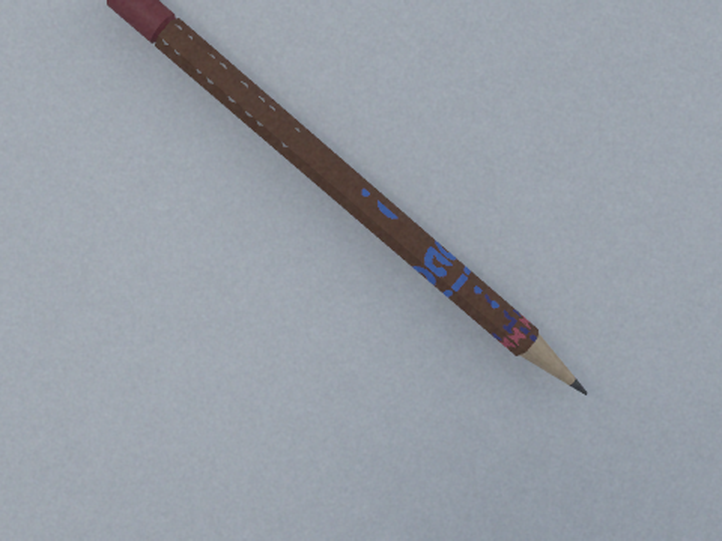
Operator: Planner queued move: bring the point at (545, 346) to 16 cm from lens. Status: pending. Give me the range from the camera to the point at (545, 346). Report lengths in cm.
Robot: 19.3 cm.
